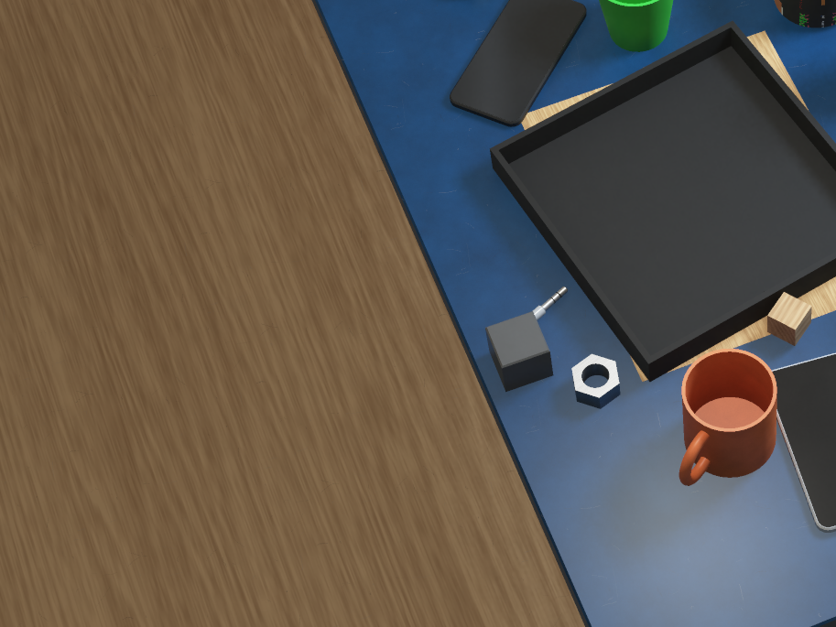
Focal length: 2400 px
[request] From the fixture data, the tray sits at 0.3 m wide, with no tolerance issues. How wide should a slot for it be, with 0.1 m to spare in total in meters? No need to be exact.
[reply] 0.4 m
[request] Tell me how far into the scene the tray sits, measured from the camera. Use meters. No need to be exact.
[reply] 2.4 m
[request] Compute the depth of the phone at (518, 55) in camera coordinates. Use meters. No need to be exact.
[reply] 2.5 m
